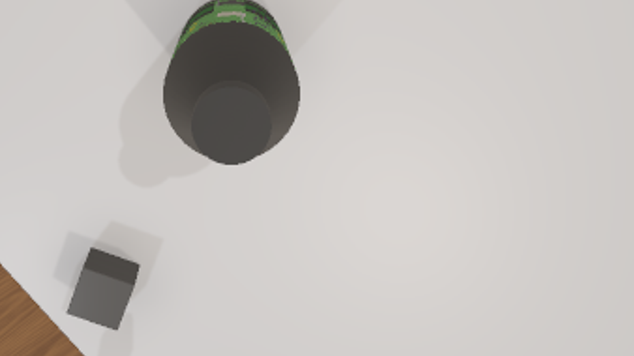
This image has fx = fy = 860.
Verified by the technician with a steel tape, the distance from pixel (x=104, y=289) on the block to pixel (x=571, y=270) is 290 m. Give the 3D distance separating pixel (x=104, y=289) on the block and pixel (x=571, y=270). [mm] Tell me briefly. I think there's been a mix-up: it looks like 287 mm, not 290 m.
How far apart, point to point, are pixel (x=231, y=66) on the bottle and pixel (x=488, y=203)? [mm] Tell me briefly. They're about 244 mm apart.
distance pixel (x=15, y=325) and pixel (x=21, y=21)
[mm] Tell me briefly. ~193 mm
